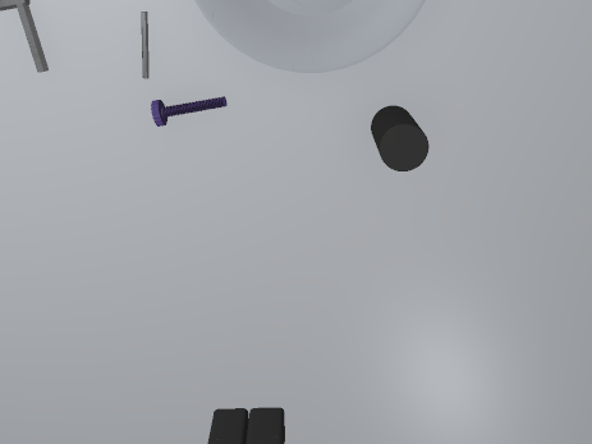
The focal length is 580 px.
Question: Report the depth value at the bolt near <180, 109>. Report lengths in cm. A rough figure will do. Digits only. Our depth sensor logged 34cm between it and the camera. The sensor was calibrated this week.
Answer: 34

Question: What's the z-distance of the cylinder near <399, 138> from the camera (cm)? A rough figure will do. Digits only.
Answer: 30

